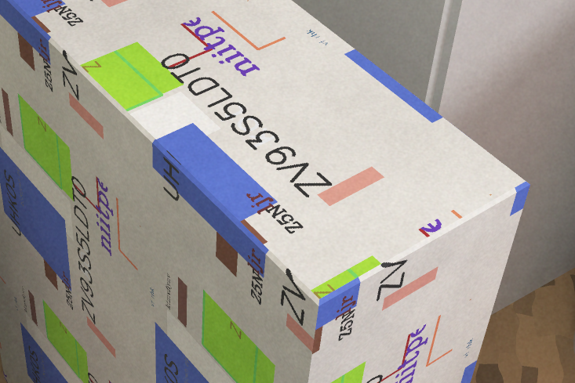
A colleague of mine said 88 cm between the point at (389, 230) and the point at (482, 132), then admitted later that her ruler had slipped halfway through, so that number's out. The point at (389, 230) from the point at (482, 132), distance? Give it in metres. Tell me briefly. Estimated: 0.166 m.
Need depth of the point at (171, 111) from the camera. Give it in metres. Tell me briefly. It's roughly 0.26 m from the lens.
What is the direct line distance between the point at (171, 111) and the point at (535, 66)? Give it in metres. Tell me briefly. About 0.17 m.
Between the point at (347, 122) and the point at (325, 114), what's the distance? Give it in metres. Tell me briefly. I'd say 0.005 m.
